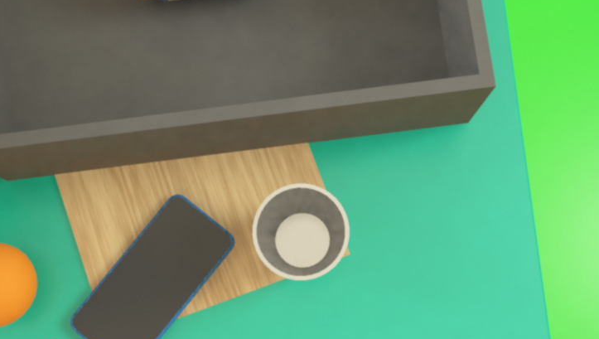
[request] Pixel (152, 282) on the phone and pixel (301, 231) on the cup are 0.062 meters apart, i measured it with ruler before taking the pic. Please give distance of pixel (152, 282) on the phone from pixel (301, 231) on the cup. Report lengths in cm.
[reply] 6.2
